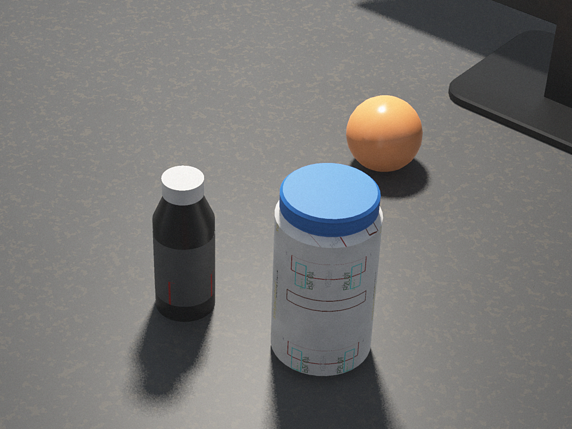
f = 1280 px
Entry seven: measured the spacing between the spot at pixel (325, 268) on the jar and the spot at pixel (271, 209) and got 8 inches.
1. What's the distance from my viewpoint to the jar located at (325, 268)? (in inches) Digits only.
29.2
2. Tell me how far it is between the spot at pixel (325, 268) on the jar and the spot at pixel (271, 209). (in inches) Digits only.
8
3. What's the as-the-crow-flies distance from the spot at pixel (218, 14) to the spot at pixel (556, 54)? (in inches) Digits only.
12.6
